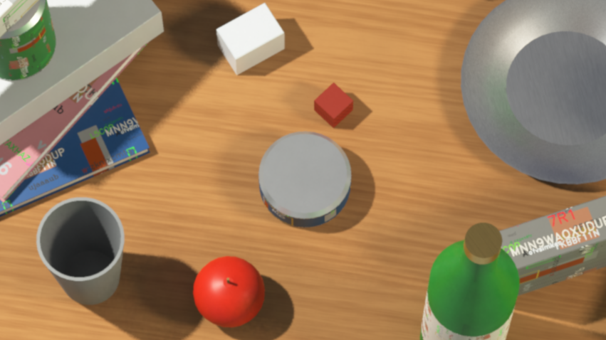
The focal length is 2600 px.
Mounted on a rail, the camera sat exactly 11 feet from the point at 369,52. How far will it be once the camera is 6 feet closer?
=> 5 feet.
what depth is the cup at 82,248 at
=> 10.7 feet.
